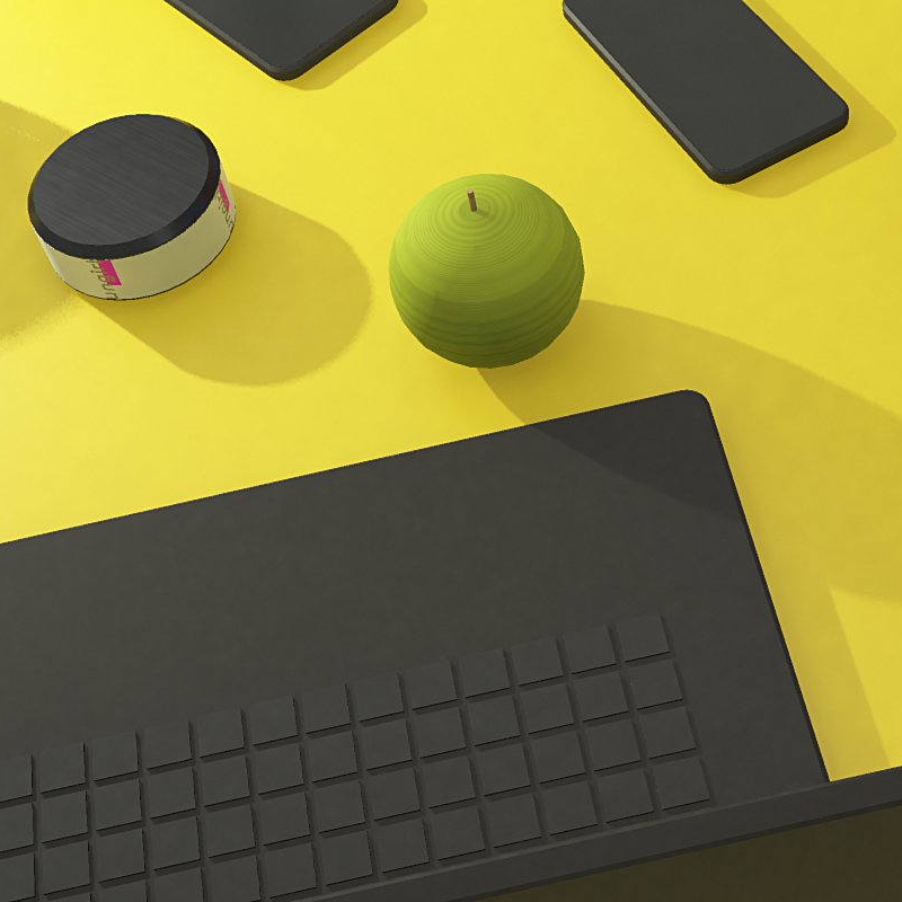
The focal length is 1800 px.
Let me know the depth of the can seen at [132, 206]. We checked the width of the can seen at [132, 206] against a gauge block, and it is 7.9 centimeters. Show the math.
True size = 7.9 cm, as given
Endpoints: (45, 250), (220, 162)
Size in pixels = sqrt((220 - 45)^2 + (250 - 162)^2) = 196 px
Depth = focal length * true size / size in pixels = 1800 * 7.9 / 196 = 72.6 cm
